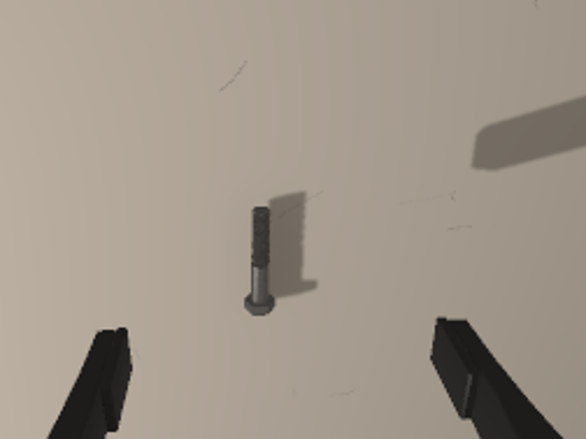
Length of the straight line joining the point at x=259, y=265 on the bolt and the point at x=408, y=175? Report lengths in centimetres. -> 5.7 cm
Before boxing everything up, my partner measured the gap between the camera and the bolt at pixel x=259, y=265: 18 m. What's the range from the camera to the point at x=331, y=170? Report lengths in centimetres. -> 17.6 cm
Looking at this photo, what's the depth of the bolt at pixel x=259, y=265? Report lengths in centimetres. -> About 17.9 cm, going by the photo. Is 18 m a typo?
